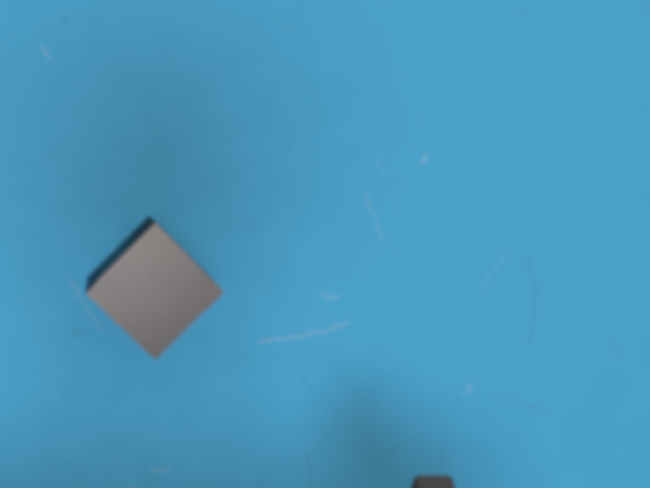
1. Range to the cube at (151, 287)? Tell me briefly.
Roughly 6.3 inches from the viewpoint.
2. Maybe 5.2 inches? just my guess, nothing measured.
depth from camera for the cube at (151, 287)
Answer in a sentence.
It's 6.3 inches away.
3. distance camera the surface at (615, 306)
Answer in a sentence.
I'd estimate 8.4 inches.
